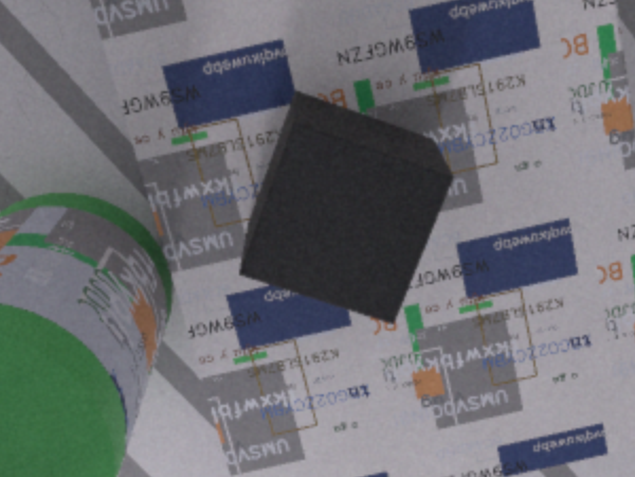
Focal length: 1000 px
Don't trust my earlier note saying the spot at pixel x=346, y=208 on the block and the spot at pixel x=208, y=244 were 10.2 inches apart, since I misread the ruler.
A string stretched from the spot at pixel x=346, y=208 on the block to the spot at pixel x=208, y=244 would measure 2.5 inches.
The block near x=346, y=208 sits 10.1 inches from the camera.
